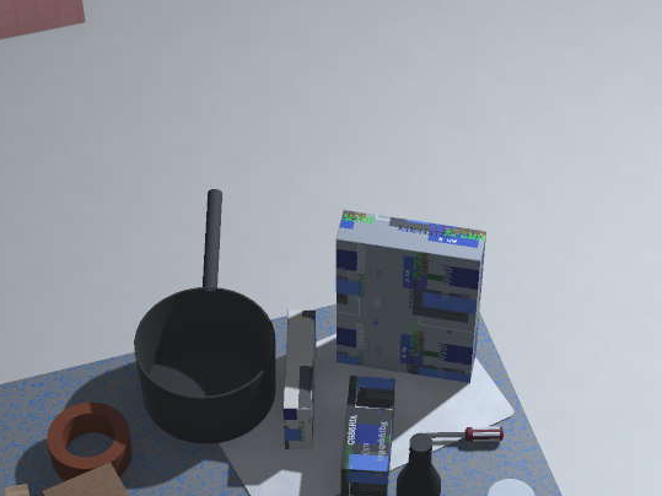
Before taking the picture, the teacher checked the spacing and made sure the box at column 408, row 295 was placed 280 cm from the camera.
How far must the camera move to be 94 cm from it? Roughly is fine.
186 cm.
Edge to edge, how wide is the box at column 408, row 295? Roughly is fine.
20 cm.
